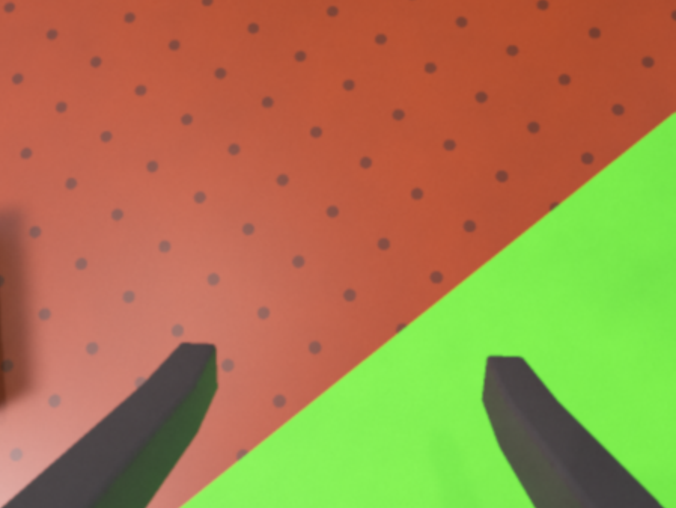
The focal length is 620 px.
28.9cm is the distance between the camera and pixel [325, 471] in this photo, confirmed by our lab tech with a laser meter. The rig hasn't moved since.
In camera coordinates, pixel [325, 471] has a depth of 28.9cm.
